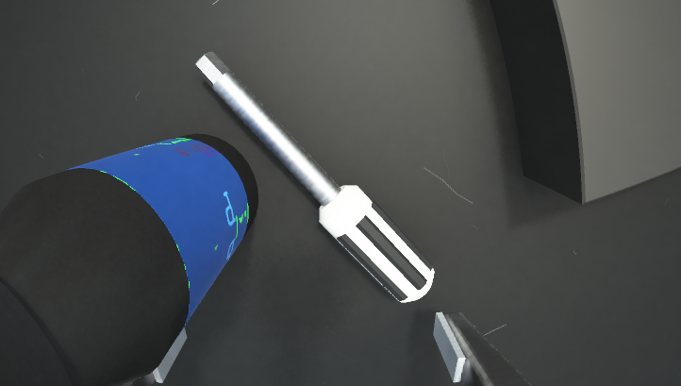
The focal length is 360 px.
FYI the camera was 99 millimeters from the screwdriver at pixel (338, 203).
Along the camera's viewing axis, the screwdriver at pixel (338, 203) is 99 millimeters out.
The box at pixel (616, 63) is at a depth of 67 millimeters.
